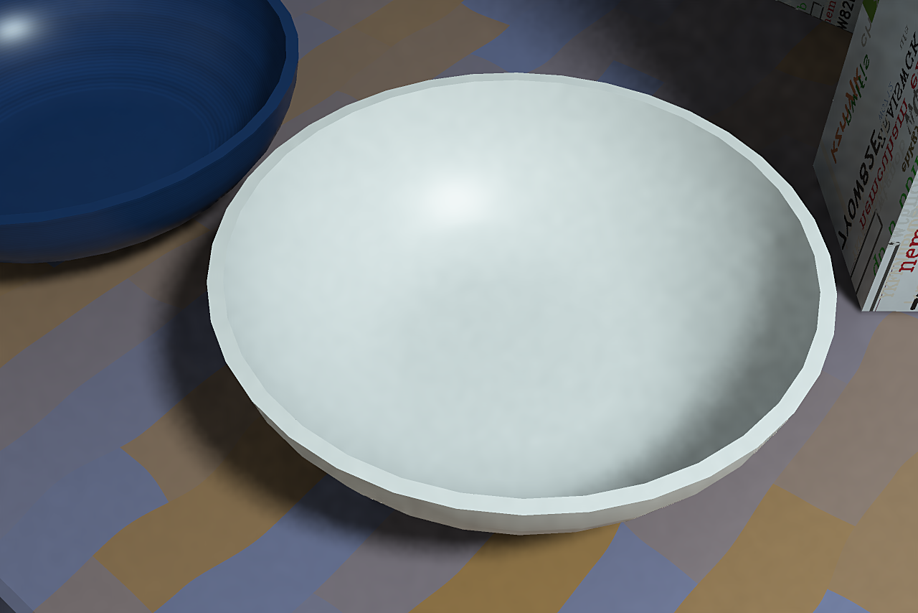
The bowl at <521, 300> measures 11.5 cm across.
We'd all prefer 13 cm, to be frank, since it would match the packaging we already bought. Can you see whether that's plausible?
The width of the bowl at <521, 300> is 11.5 cm.
